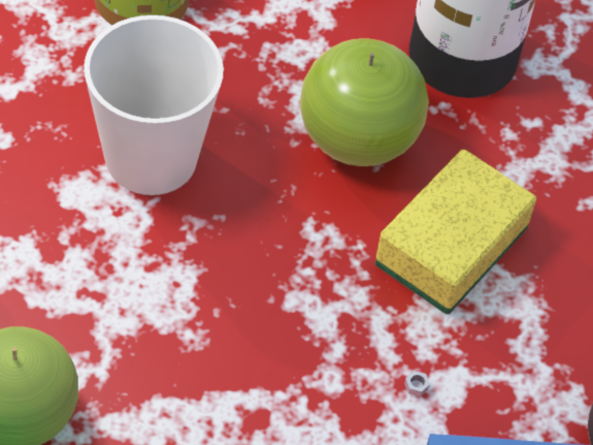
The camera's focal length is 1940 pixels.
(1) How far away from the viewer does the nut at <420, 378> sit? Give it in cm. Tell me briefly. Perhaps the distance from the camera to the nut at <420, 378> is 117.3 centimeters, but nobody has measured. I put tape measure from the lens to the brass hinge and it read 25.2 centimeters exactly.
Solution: It's 118.2 centimeters away.
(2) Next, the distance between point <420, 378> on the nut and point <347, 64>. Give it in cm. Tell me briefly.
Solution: Just about 20.5 centimeters.
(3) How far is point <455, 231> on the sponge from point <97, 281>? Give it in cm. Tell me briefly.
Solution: Approximately 22.5 centimeters.
